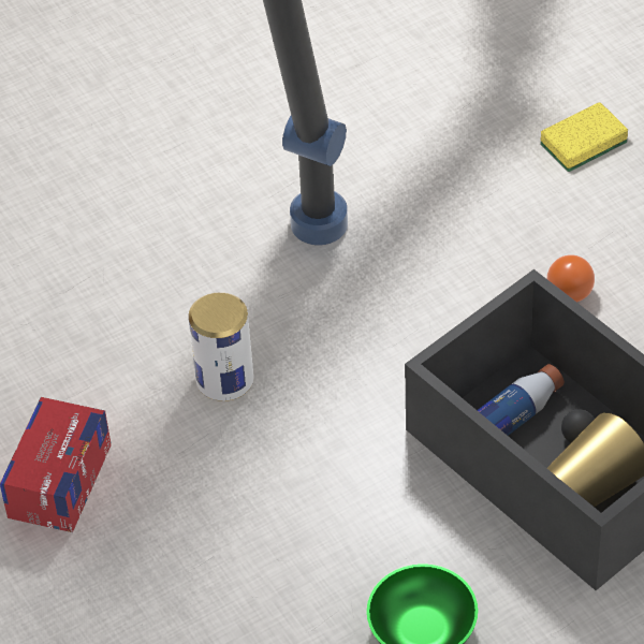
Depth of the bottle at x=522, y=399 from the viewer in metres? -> 2.72
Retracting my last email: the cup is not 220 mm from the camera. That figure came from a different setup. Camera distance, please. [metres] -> 2.62
